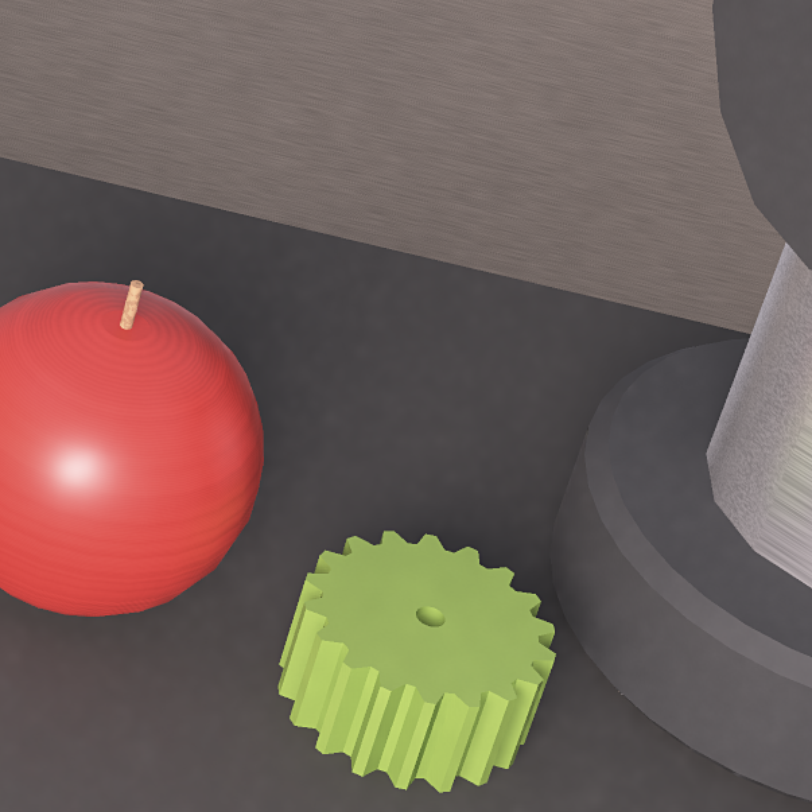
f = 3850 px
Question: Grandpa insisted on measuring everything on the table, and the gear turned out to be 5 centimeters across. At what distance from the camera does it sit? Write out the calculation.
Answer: Physical size ~ 5.0 cm (from the question)
Endpoints: (293, 621), (537, 702)
Apparent size = sqrt((537 - 293)**2 + (702 - 621)**2) = 257 px
Distance = focal length * physical size / apparent size = 3850 * 5.0 / 257 = 74.9 cm
